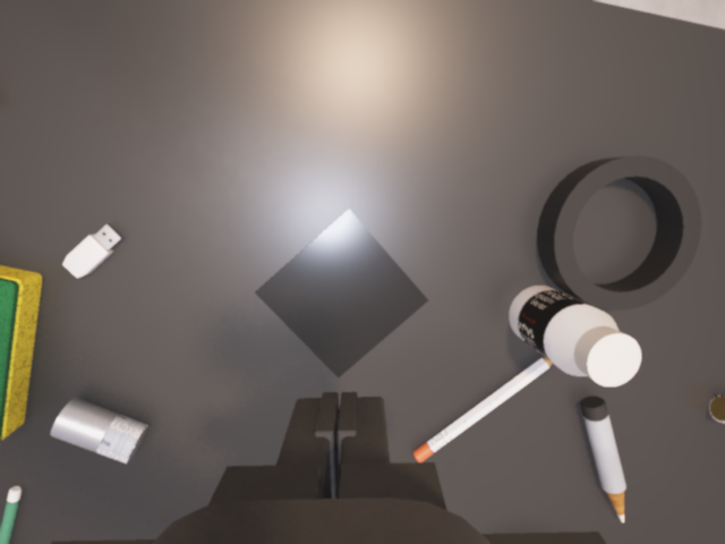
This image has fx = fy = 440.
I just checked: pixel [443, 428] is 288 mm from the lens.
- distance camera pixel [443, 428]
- 288 mm
